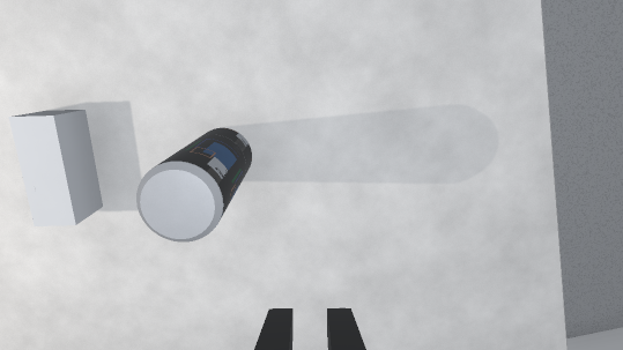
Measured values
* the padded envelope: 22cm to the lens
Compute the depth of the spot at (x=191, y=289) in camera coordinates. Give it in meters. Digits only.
0.394
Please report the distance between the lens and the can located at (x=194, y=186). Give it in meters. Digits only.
0.222
